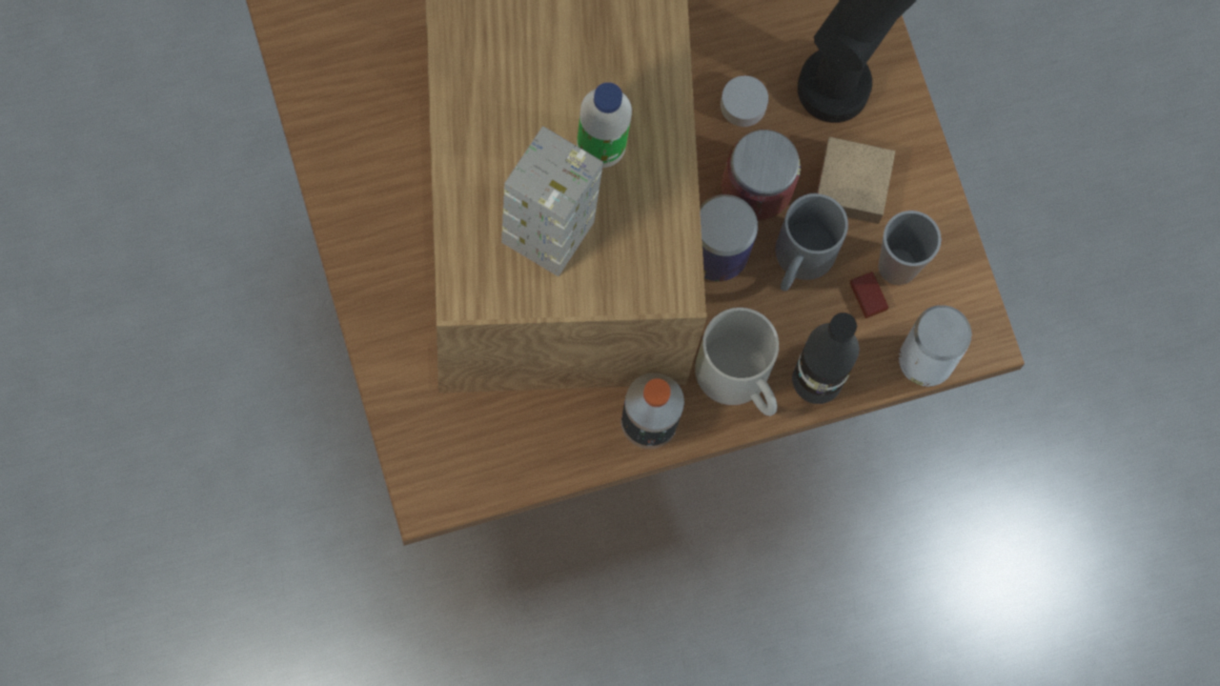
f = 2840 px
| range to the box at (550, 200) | 9.4 ft |
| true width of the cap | 0.2 ft |
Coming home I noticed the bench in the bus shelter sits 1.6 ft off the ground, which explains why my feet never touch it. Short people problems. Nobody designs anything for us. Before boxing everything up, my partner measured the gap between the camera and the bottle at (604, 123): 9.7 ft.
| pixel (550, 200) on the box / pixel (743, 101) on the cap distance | 1.9 ft |
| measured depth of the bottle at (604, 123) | 9.7 ft |
